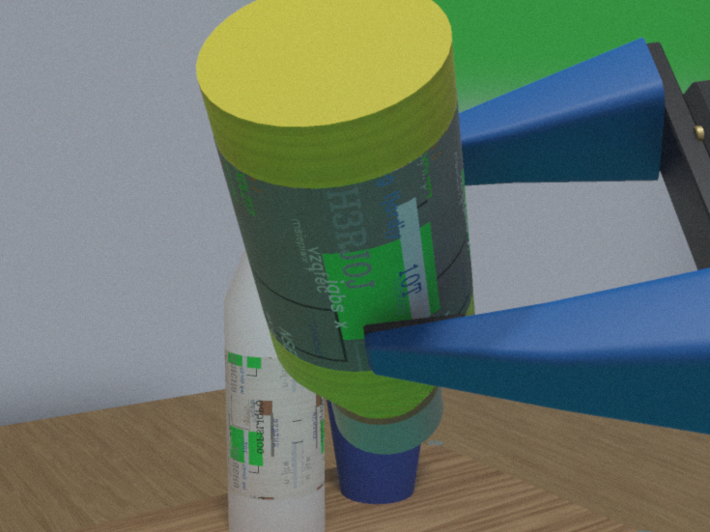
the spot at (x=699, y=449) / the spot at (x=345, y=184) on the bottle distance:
386 centimeters
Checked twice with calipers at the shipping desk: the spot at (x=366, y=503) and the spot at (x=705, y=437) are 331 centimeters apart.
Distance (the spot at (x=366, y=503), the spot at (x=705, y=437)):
331 centimeters
